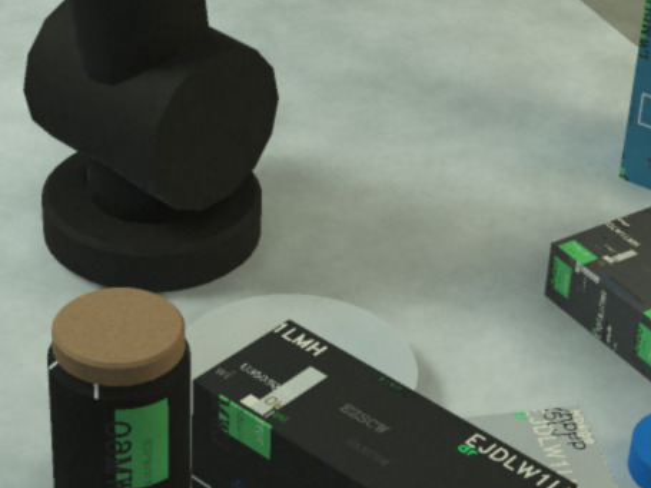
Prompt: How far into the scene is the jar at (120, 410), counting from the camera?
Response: Around 39.2in.

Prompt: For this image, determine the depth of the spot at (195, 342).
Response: Close to 46in.

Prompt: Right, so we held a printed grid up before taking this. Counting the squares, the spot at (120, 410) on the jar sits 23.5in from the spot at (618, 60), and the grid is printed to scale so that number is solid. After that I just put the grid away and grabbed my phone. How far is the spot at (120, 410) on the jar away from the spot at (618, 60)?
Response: It comes to 23.5in.

